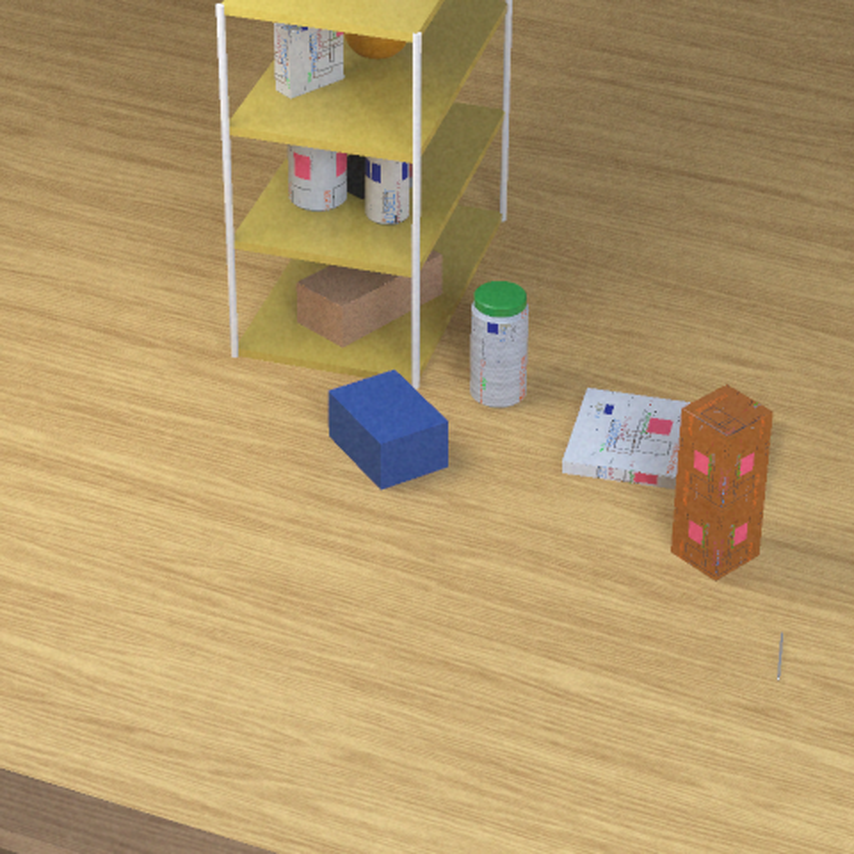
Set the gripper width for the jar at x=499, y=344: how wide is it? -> About 0.07 metres
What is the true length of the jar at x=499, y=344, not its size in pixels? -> About 0.15 metres
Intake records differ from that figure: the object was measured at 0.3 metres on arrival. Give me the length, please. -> 0.3 metres
